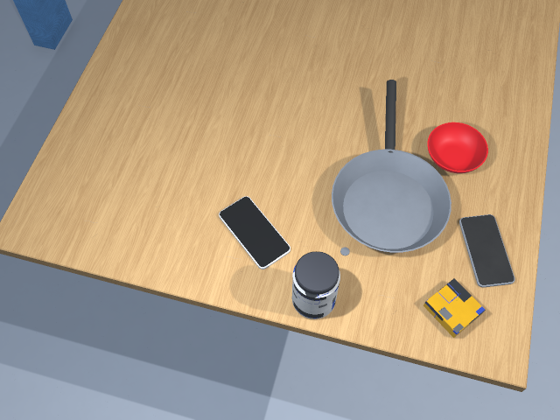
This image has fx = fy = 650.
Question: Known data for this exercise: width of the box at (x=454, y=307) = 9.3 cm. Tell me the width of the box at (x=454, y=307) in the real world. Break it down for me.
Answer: Real size: about 9.3 cm, as given
There's nothing to calculate: the width is 9.3 cm.
